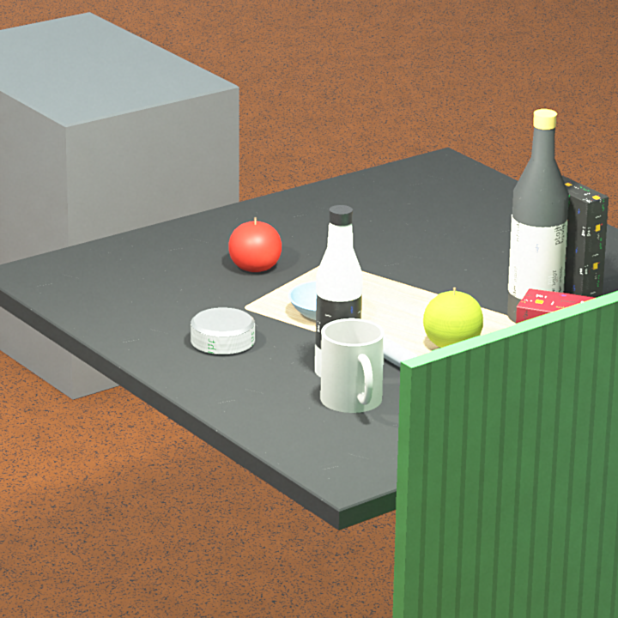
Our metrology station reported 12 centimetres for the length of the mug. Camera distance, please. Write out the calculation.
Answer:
Actual span = 12.0 cm (your figure)
Edges: (352, 319), (352, 412)
Span in the image = 412 - 319 = 93 px
Focal length ~ 2650 px
Depth = focal length * actual span / span in the image = 2650 * 12.0 / 93 = 341.9 cm
